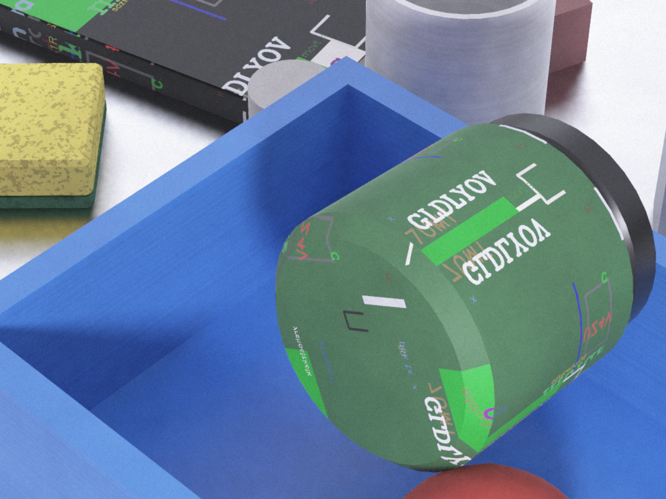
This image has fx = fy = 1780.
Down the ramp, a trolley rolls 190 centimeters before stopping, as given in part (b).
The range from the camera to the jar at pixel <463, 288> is 51.2 centimeters.
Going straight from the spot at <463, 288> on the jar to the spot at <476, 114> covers 20.8 centimeters.
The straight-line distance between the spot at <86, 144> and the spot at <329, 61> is 12 centimeters.
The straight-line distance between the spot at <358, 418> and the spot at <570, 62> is 29.4 centimeters.
